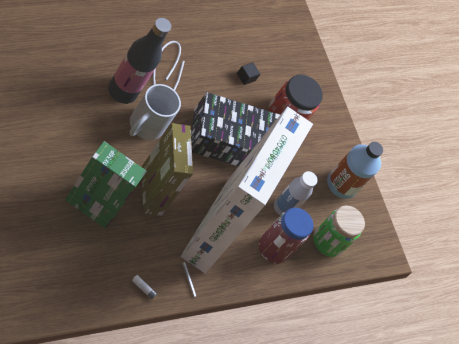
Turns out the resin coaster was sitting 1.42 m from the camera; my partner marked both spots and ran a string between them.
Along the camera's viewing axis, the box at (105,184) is 2.57 m out.
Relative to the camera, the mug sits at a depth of 2.71 m.
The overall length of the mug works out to 0.11 m.
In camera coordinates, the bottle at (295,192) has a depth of 2.76 m.
